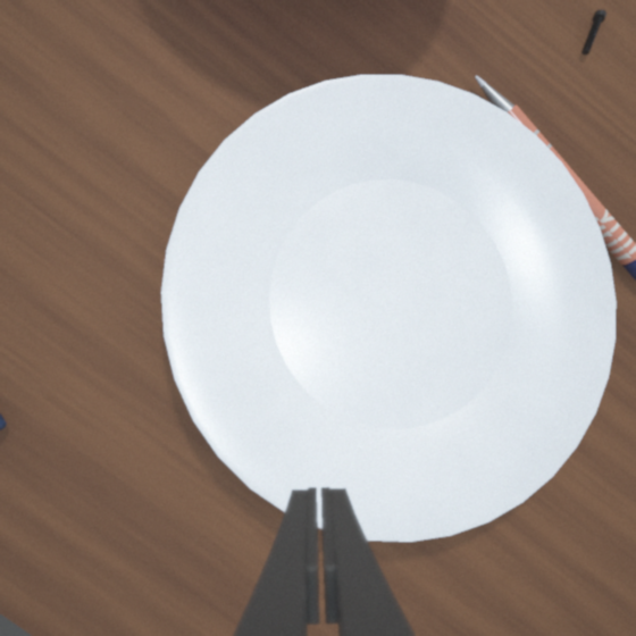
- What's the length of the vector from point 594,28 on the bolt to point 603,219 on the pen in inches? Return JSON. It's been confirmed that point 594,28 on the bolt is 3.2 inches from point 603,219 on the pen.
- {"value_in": 3.2}
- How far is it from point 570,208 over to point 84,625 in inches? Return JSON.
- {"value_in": 8.5}
